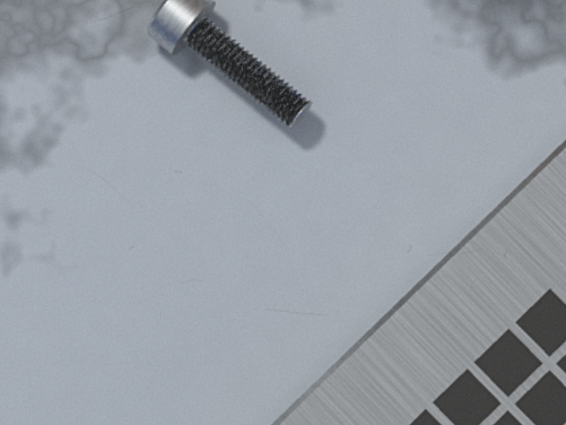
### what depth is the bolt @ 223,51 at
Approximately 913 mm.

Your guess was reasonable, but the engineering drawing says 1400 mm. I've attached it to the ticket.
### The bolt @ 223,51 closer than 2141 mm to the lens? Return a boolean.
True

